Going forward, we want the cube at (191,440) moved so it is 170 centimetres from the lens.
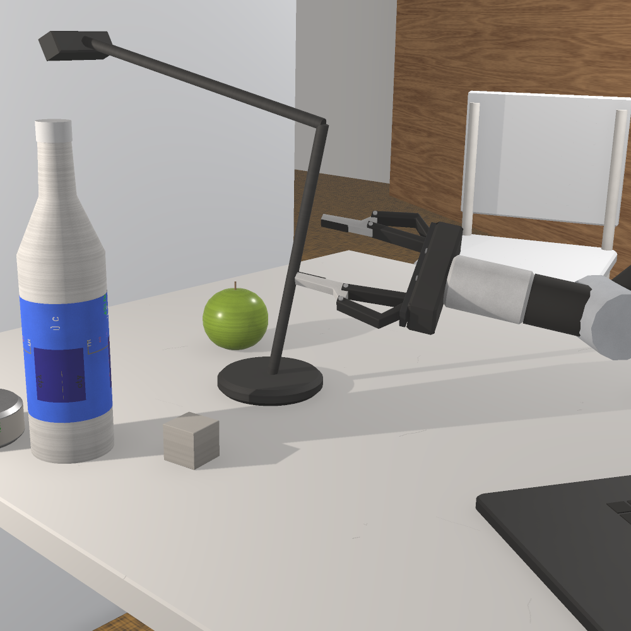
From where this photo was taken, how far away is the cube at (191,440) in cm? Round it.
84 centimetres.
